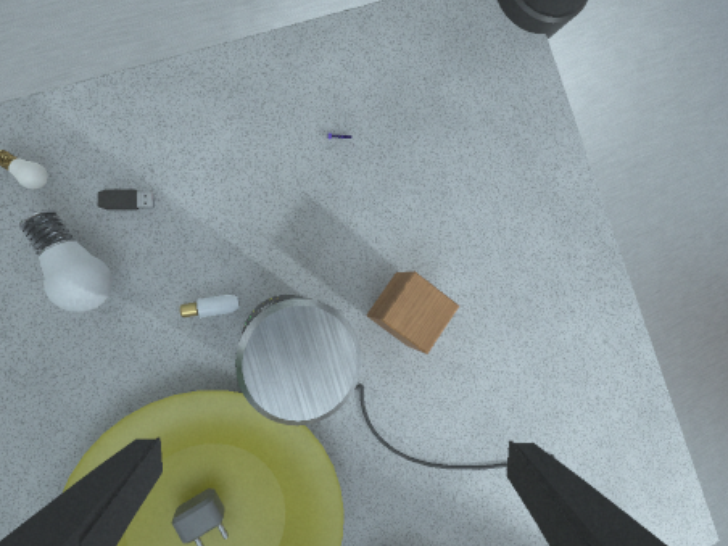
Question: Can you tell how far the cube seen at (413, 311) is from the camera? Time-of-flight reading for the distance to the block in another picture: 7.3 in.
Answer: 12.7 in

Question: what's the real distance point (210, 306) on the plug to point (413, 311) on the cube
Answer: 6.2 in

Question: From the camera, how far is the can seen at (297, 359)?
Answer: 9.3 in

